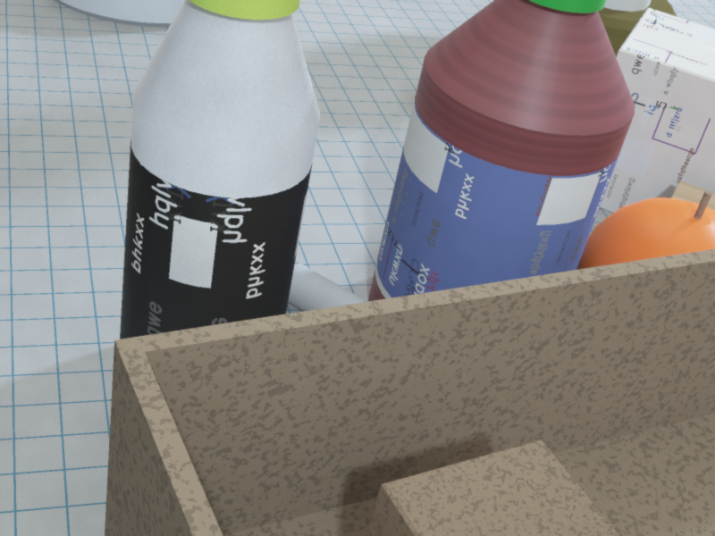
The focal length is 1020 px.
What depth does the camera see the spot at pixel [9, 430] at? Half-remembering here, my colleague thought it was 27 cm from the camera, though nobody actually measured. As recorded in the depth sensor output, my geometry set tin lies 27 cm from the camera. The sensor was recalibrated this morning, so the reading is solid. 29.8 cm
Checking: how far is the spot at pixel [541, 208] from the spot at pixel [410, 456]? 8.6 cm
